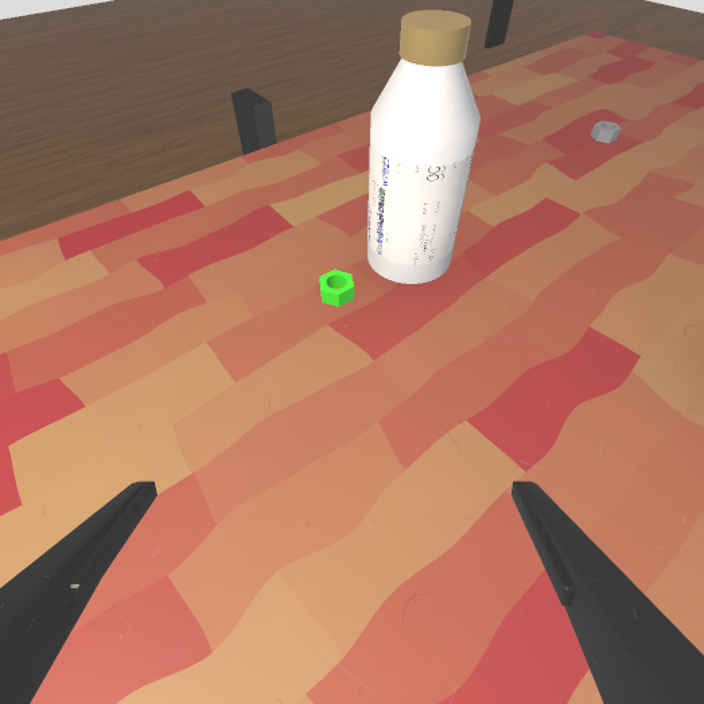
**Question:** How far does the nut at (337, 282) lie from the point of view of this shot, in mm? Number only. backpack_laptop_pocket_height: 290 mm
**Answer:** 264

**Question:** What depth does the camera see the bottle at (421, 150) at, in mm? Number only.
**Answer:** 204

